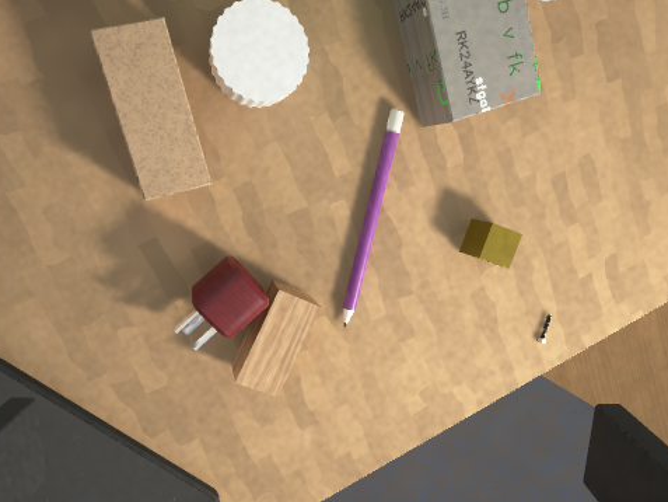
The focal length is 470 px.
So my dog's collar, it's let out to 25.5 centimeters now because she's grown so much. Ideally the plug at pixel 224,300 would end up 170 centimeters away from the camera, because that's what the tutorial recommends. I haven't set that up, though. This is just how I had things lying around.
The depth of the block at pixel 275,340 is 24.1 centimeters.
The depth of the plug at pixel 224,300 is 21.6 centimeters.
